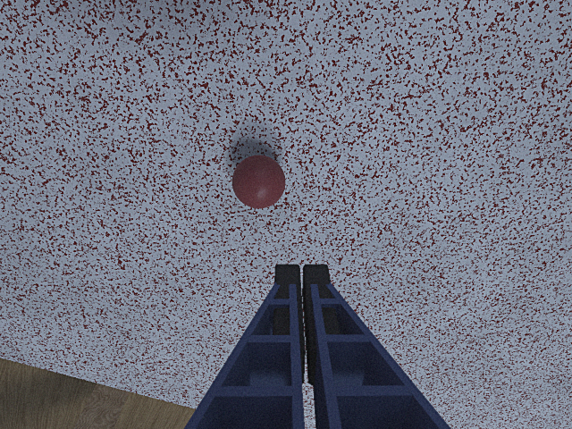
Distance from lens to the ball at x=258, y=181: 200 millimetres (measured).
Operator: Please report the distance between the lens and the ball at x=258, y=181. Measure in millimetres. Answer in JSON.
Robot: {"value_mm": 200}
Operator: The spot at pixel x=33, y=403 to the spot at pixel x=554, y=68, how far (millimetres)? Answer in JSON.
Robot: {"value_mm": 1740}
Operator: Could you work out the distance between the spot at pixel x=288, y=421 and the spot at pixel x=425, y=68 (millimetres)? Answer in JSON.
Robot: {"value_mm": 204}
